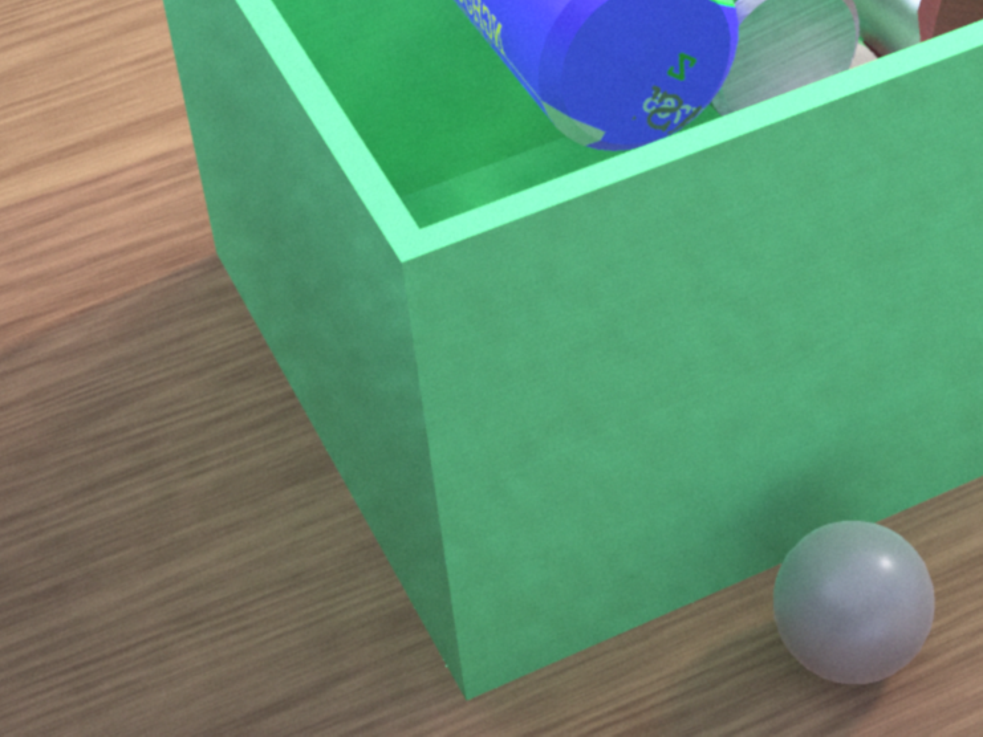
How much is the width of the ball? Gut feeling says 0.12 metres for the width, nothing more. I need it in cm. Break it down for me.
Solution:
Distance from the camera: about 91.4 cm
Opposite edges: (774, 602), (934, 602)
Size in pixels = 934 - 774 = 160 px
Focal length: about 2640 px
Real size = distance from the camera * size in pixels / focal length = 91.4 * 160 / 2640 = 5.5 cm
